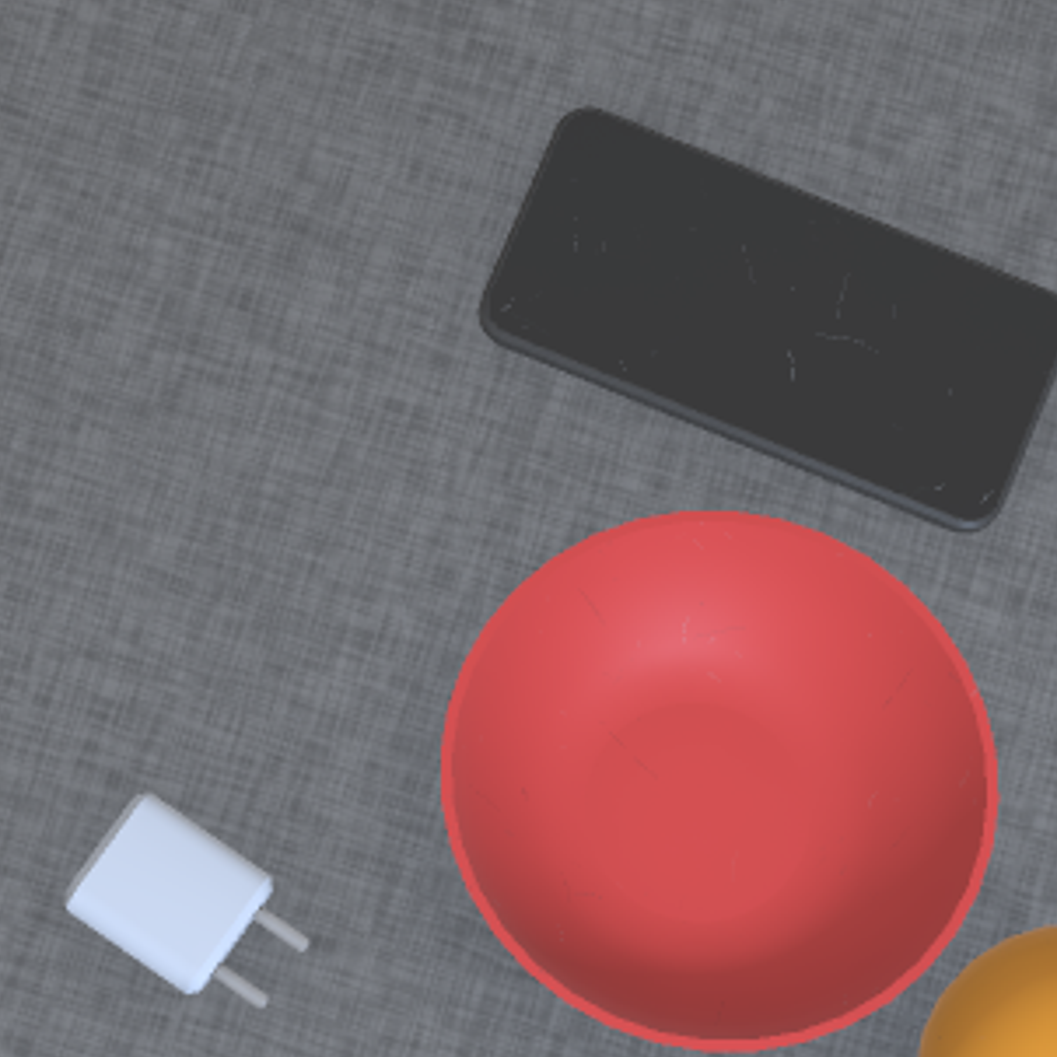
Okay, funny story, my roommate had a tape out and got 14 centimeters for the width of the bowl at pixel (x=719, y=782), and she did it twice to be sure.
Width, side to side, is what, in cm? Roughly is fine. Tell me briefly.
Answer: Width-wise, the bowl at pixel (x=719, y=782) comes in at 14 centimeters.
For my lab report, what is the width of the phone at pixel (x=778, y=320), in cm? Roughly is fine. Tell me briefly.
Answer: The phone at pixel (x=778, y=320) has a width of 7 centimeters.
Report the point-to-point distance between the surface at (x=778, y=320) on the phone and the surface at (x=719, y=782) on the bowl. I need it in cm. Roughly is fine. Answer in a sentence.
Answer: Going straight from the surface at (x=778, y=320) on the phone to the surface at (x=719, y=782) on the bowl covers 13 centimeters.
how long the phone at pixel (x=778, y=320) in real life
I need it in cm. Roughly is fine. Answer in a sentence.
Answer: The span of the phone at pixel (x=778, y=320) along its longest direction is 15 centimeters.
